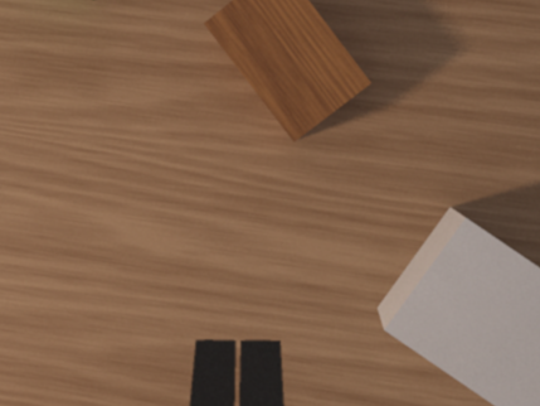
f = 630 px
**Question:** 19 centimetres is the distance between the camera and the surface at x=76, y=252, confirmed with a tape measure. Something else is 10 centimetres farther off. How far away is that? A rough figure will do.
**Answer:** Going by the figure you gave, it's 29 centimetres.

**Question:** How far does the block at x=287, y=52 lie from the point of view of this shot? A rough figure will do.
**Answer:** The camera sees the block at x=287, y=52 at a depth of 16 centimetres.

